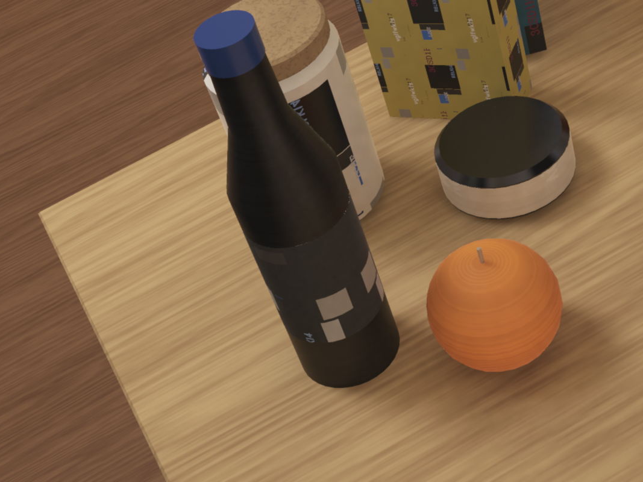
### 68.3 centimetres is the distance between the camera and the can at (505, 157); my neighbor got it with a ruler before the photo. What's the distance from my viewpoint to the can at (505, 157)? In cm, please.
68.3

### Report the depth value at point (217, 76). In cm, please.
52.6

